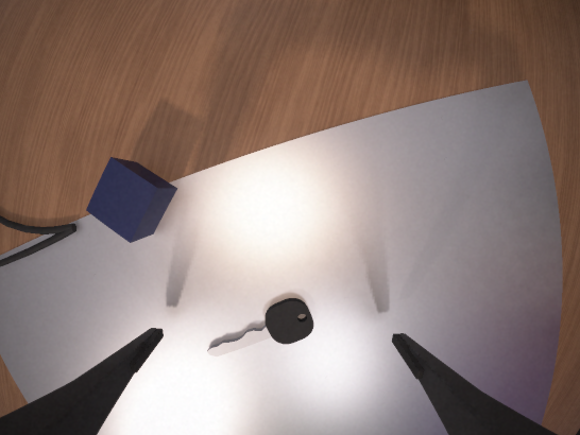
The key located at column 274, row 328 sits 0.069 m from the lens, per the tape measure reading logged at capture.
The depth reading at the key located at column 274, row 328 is 0.069 m.
